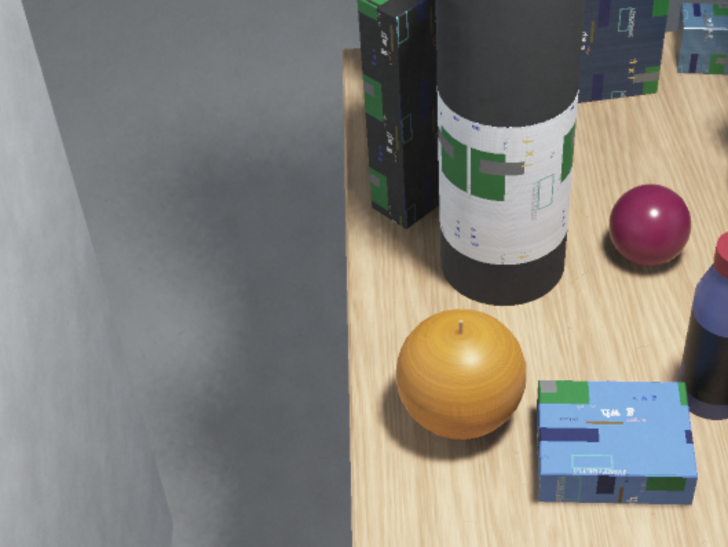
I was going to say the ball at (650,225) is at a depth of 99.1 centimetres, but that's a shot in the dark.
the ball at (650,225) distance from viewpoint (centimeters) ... 84.3
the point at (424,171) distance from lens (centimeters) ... 90.1
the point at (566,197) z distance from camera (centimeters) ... 82.3
